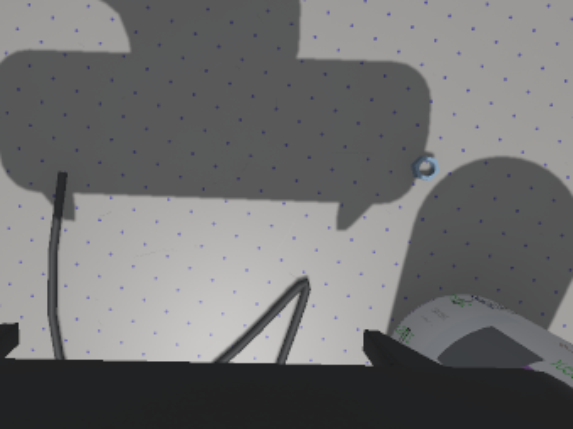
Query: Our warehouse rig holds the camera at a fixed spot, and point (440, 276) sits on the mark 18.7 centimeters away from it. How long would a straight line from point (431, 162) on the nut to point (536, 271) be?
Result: Approximately 5.9 centimeters.
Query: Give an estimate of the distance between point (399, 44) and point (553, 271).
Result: Approximately 10.4 centimeters.
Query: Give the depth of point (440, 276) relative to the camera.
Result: 18.7 centimeters.
